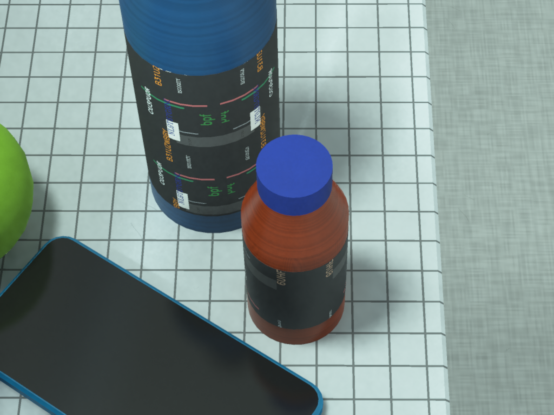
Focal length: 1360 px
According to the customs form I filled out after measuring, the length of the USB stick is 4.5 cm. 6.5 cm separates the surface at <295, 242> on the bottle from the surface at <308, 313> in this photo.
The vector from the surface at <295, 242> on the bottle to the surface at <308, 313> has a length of 6.5 cm.
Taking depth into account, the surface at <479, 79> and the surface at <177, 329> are 154.5 cm apart.
